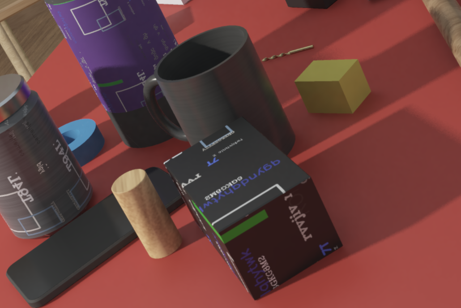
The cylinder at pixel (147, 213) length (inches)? 2.7
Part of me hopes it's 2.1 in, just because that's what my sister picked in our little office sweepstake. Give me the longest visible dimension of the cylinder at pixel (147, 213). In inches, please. 2.7
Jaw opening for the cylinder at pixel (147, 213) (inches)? 1.1
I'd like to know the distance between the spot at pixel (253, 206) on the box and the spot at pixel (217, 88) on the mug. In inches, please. 5.4
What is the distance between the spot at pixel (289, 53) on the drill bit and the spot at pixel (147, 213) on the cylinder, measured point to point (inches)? 11
